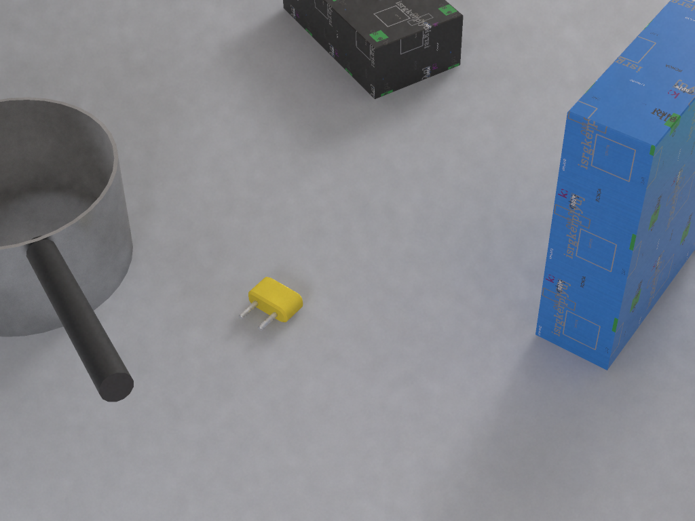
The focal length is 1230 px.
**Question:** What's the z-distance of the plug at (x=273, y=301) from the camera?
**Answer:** 92.3 centimeters

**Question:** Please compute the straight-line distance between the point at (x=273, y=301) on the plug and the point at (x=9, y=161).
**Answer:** 26.3 centimeters

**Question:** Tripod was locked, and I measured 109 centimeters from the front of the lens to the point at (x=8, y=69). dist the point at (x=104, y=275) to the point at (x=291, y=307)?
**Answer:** 13.7 centimeters

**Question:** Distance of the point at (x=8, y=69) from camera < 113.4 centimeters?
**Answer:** Yes

